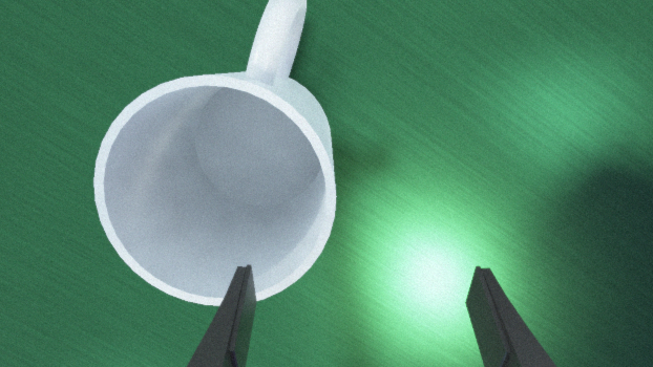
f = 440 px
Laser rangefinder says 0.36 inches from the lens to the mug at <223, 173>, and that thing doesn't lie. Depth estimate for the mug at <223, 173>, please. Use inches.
About 9 inches, going by the photo. Is 0.36 inches a typo?
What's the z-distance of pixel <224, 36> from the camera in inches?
9 inches.
